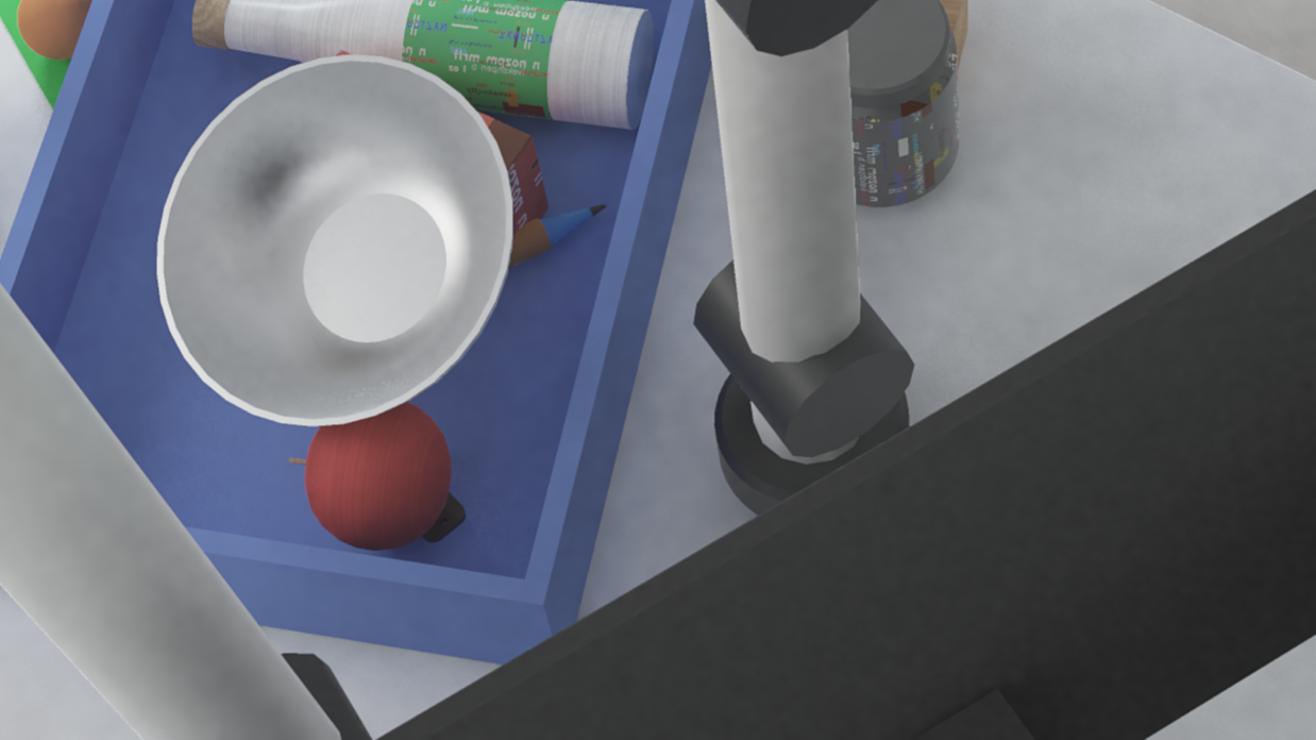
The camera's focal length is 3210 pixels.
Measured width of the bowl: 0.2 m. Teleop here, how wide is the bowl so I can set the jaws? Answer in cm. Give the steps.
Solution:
Actual span: about 20.0 cm (as stated)
There's nothing to calculate: the width is 20.0 cm.
